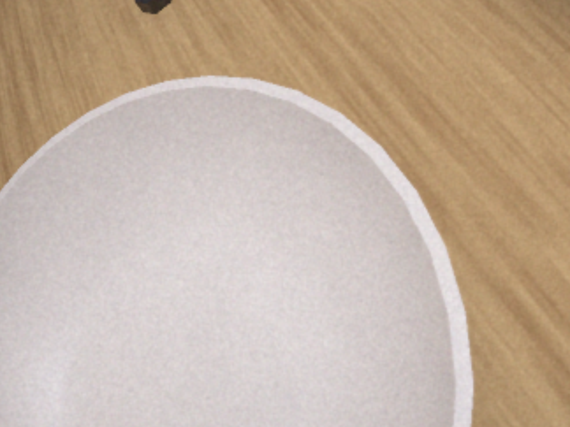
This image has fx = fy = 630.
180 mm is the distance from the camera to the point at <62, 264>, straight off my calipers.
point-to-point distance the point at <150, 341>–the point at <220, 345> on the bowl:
23 mm
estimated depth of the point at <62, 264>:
180 mm
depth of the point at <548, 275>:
136 mm
